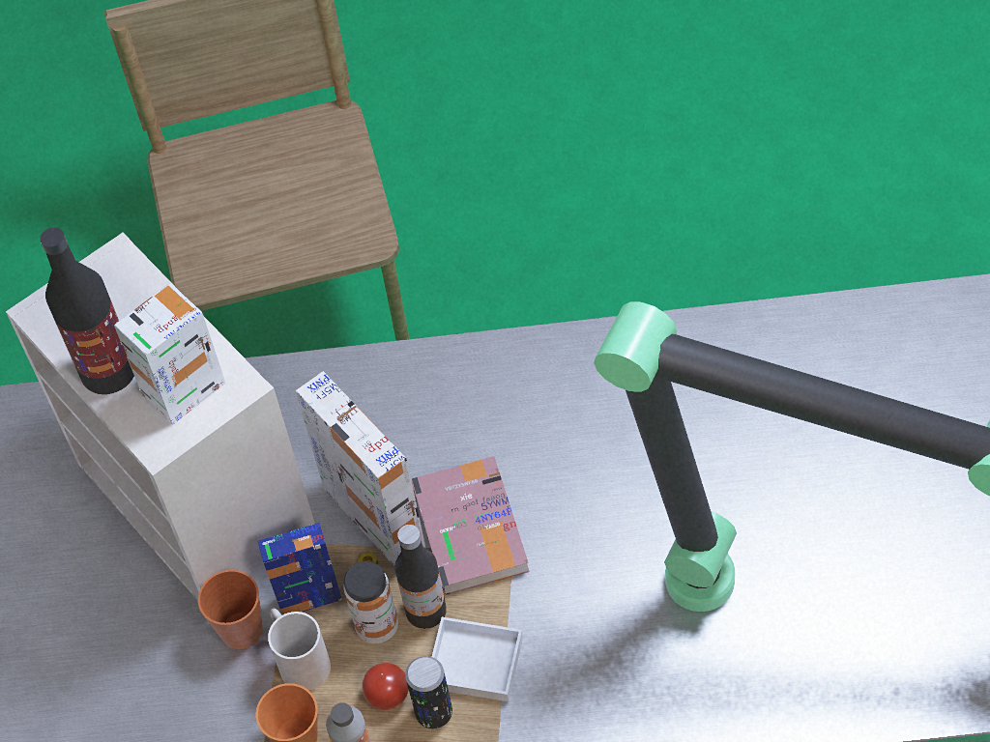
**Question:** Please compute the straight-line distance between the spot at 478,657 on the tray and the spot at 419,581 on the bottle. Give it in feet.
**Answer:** 0.5 feet

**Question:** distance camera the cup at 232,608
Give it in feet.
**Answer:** 10 feet

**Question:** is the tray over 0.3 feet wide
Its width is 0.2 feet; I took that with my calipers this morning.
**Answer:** nope

